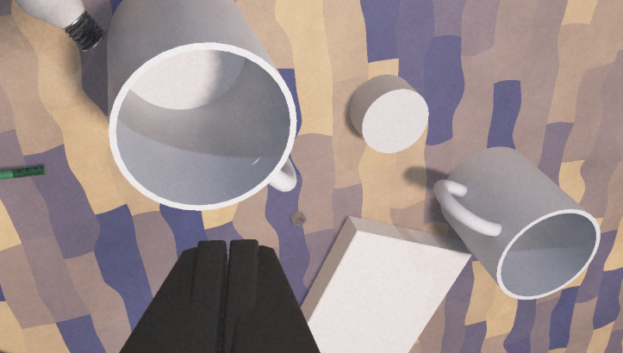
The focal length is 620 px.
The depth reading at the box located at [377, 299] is 19.8 inches.
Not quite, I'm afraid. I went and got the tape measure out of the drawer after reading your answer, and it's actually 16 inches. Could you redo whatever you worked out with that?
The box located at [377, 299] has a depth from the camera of 16 inches.
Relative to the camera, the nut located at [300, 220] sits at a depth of 14.7 inches.
